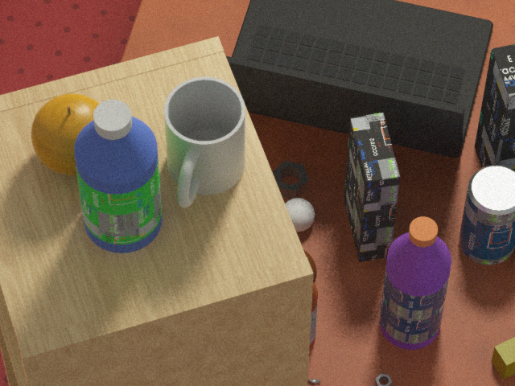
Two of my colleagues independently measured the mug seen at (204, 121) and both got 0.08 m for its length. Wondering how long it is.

0.08 m

